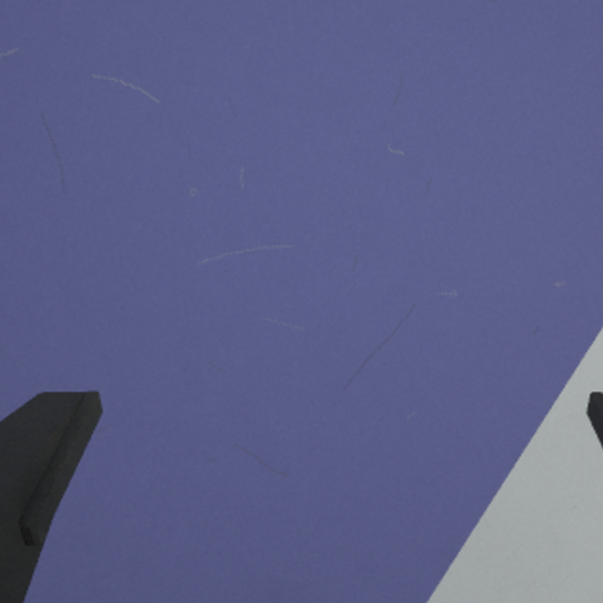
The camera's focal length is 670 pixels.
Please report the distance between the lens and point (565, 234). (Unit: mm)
231 millimeters
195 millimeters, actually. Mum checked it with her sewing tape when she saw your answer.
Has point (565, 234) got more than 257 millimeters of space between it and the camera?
no
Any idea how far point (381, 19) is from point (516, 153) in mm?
55 millimeters
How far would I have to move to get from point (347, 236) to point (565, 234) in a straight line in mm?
67 millimeters
